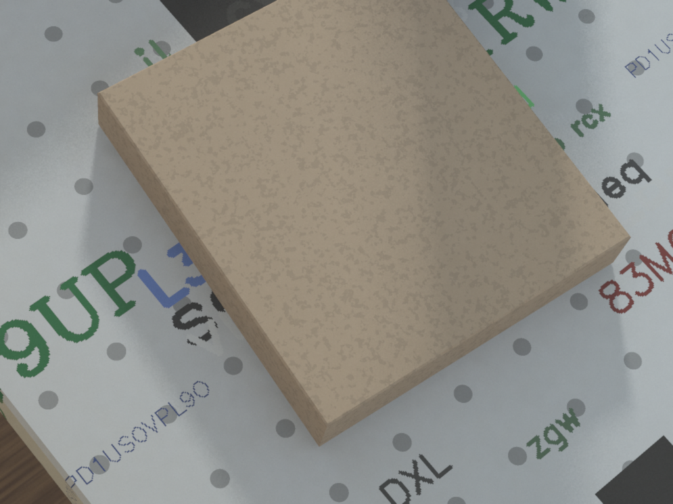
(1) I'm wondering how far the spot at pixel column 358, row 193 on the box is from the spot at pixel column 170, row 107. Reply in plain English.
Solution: Straight line: 0.085m.
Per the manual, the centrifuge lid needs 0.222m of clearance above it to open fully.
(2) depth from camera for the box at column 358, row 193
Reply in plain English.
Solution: It's 0.664m away.
